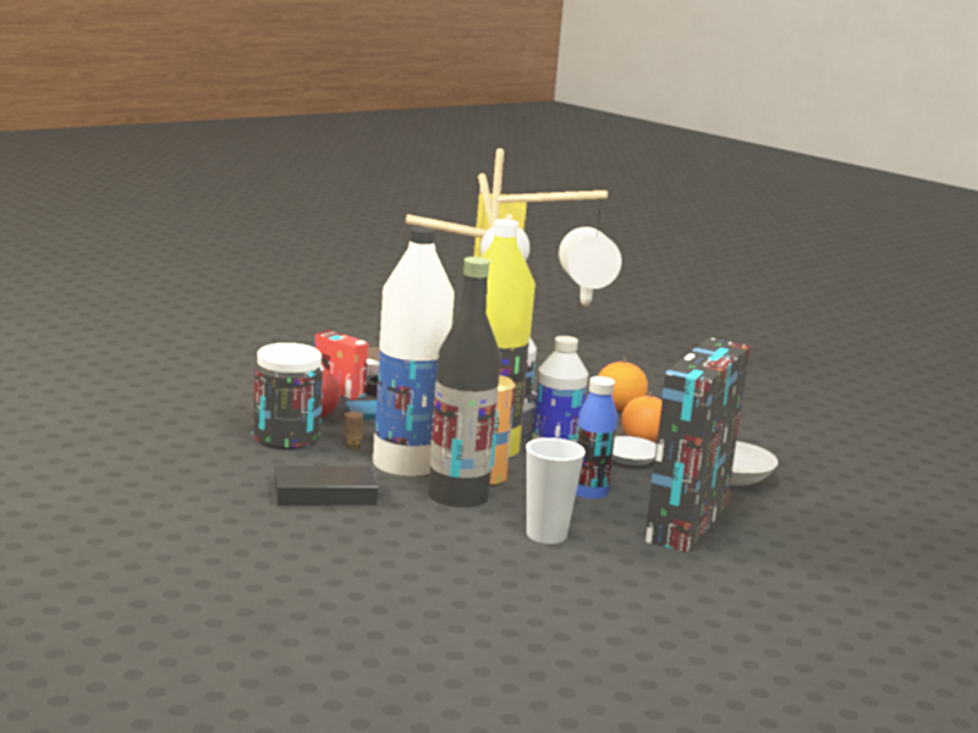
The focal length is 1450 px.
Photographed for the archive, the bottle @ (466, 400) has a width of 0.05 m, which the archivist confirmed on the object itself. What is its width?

0.05 m

